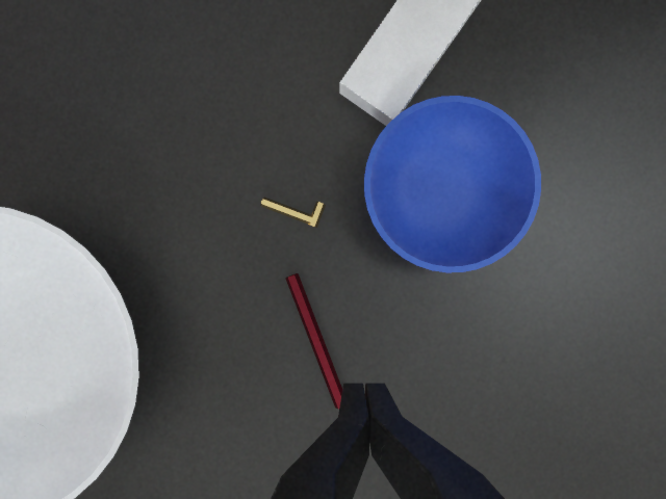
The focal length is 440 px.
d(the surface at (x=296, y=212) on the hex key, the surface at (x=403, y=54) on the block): 10 centimetres
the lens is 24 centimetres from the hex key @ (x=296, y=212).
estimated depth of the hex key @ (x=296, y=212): 24 centimetres
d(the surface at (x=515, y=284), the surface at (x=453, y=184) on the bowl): 7 centimetres
